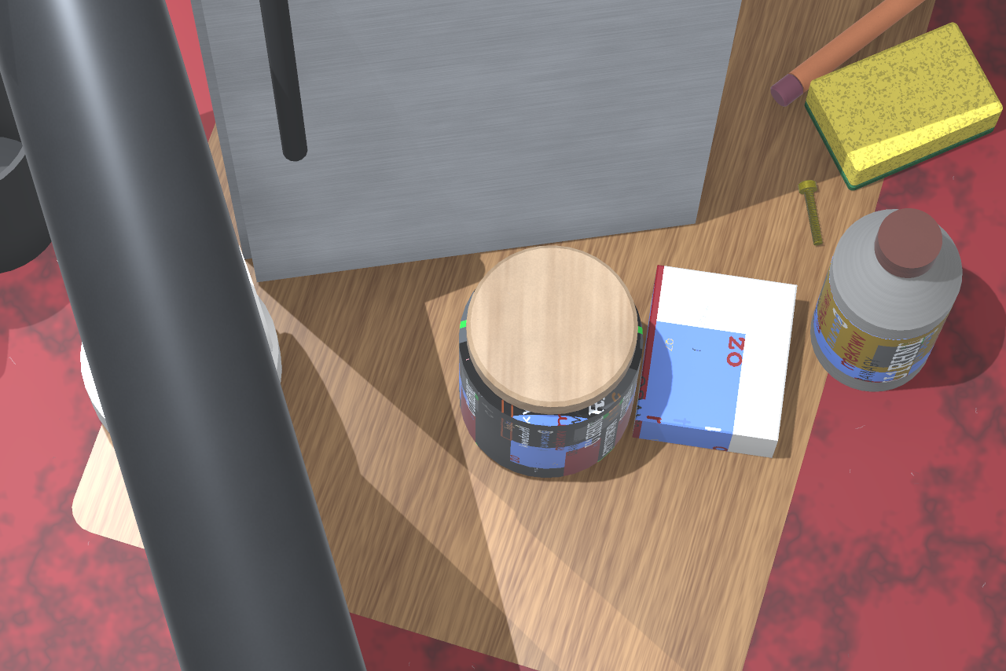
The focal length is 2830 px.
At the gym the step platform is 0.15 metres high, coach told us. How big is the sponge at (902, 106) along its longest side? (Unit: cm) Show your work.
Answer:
Depth ≈ 145.9 cm
Opposite edges: (822, 140), (983, 72)
Size in the image = sqrt((983 - 822)^2 + (140 - 72)^2) = 175 px
Real size = depth * size in the image / focal length = 145.9 * 175 / 2830 = 9.0 cm
